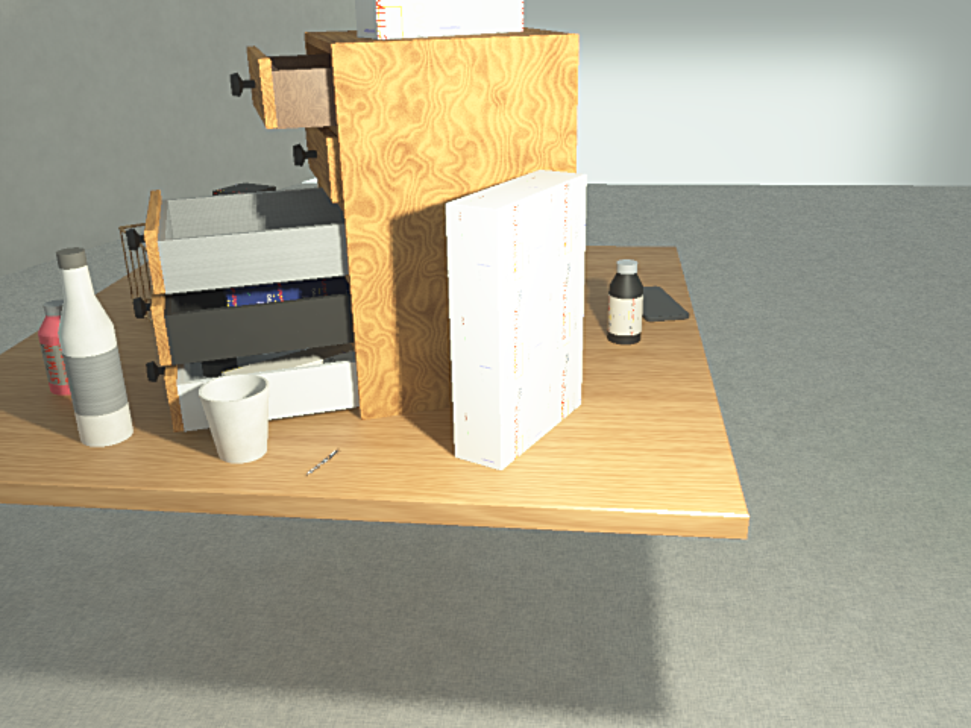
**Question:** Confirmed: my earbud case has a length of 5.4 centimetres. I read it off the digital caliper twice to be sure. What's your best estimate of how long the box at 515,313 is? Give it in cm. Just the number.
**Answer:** 30.9

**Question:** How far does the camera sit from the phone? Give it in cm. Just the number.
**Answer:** 148.3

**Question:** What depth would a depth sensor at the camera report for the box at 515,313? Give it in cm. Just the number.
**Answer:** 97.6

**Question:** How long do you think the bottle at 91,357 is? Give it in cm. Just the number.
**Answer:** 23.4

